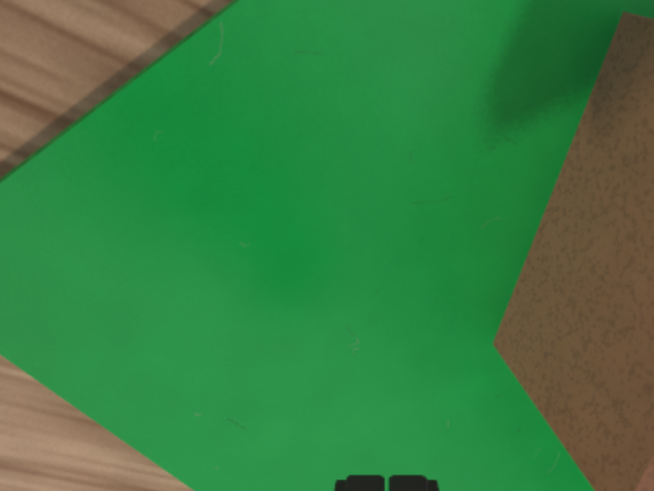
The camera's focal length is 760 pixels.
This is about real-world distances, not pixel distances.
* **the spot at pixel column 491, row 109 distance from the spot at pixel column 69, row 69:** 3.7 in
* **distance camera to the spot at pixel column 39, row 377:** 7.3 in
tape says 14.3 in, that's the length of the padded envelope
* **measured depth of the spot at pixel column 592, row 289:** 6.9 in
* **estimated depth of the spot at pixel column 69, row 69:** 6.1 in
